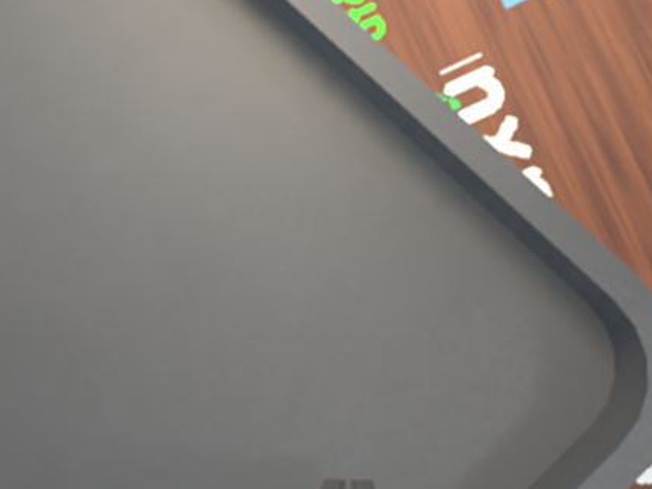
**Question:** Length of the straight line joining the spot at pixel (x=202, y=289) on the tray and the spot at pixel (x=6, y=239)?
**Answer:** 6.3 centimeters

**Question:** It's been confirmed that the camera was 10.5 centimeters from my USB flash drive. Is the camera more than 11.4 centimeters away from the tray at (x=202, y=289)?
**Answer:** Yes

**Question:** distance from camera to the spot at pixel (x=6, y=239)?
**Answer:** 18 centimeters

